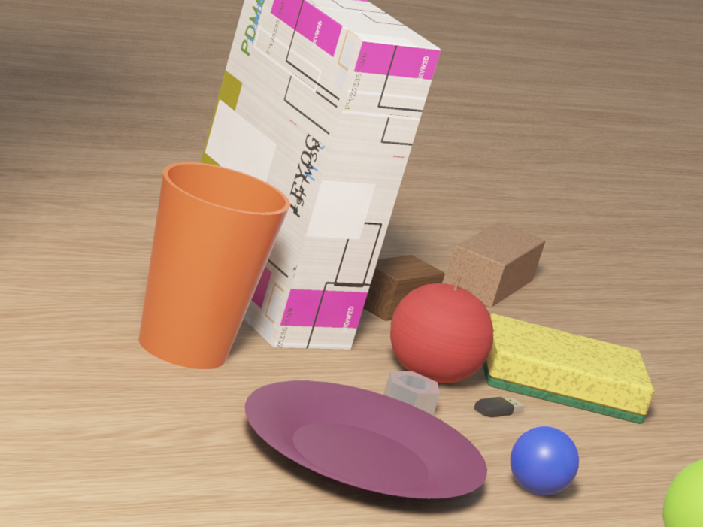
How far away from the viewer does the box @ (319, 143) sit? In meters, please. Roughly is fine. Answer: 1.6 meters
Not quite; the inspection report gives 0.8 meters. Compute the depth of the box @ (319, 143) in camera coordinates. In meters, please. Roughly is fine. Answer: 0.8 meters
